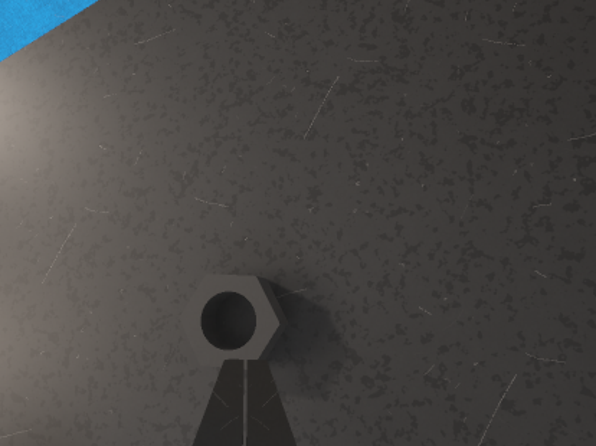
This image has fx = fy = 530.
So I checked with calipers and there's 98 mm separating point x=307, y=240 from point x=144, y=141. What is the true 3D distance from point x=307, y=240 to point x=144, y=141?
The answer is 98 mm.
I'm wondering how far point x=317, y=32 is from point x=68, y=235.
Straight line: 161 mm.
